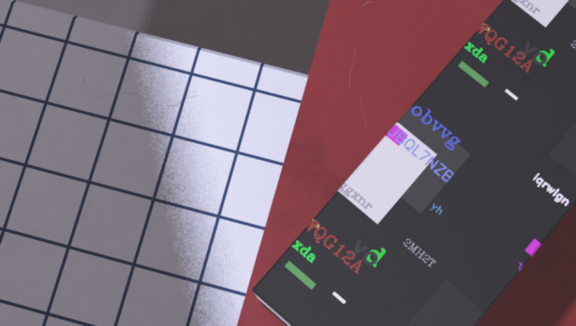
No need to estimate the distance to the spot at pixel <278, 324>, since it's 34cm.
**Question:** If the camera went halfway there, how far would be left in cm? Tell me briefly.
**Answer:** That would be 17 centimeters.

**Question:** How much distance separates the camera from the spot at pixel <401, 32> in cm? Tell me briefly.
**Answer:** The camera is 36.3 centimeters from the spot at pixel <401, 32>.

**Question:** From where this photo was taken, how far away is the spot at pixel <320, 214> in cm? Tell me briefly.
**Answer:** 26.4 centimeters.

